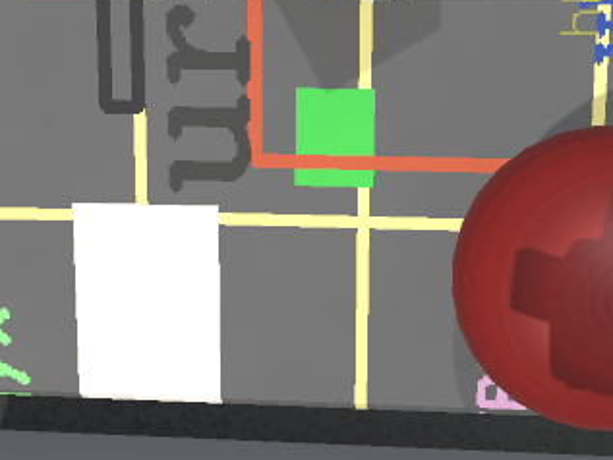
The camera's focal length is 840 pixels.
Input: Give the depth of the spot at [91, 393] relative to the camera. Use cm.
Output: Around 24 cm
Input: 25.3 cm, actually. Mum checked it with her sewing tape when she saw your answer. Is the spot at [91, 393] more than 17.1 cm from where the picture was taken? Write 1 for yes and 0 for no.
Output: 1
